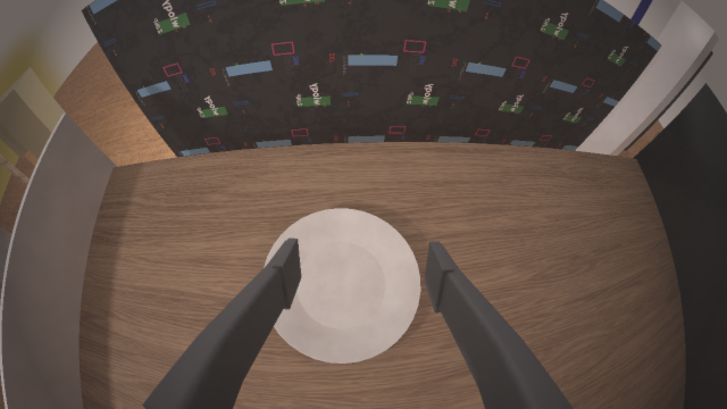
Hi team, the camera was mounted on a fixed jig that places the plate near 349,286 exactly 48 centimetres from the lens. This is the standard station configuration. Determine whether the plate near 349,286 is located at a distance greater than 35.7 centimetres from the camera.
yes

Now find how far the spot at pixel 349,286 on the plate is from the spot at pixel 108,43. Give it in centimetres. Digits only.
99.6

